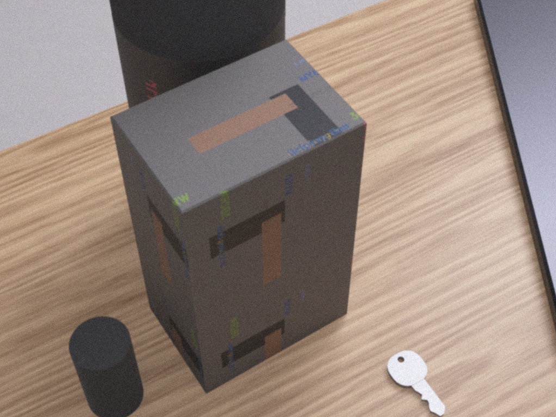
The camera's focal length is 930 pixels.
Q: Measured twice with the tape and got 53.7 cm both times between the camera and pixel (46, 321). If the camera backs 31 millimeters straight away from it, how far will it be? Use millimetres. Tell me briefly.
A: It works out to 568 millimeters.
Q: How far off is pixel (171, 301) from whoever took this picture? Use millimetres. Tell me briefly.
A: Depth: 479 millimeters.
